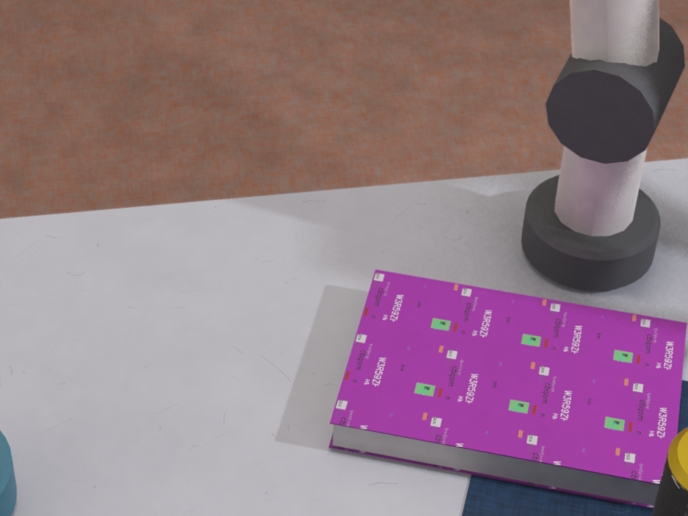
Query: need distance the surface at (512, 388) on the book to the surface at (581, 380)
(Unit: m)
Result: 0.043
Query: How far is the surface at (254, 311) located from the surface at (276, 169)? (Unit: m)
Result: 1.174
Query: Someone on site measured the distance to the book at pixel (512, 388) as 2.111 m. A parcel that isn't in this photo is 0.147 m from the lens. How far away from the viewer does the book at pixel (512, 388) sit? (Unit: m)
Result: 2.111
